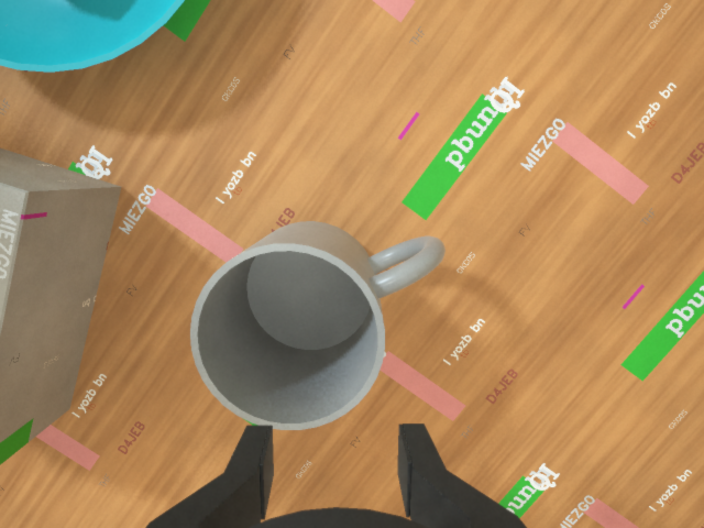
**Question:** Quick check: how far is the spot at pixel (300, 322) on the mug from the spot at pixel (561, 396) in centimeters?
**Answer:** 16.3 centimeters

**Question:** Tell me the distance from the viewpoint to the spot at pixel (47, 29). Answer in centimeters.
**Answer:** 25.4 centimeters

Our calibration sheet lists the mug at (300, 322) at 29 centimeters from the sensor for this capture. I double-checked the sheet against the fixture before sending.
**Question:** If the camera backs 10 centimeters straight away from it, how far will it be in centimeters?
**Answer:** 39 centimeters

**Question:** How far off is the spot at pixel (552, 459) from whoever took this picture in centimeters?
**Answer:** 30.7 centimeters

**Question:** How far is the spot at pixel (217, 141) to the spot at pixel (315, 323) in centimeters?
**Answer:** 11.7 centimeters

